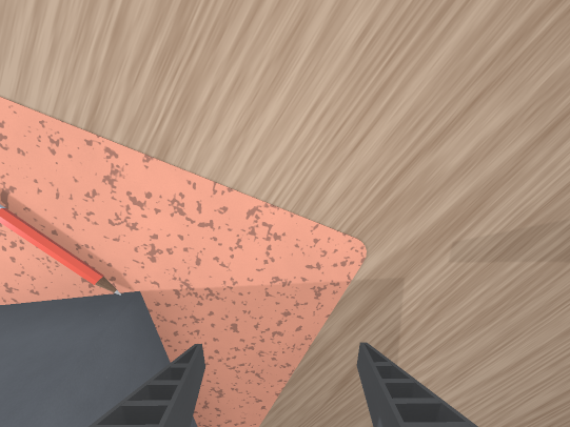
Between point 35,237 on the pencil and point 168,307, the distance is 9.2 cm.
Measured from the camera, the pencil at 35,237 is 14.9 cm away.
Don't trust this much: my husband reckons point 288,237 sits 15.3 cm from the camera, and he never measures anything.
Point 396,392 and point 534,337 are 19.4 cm apart.
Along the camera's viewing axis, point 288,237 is 15.8 cm out.
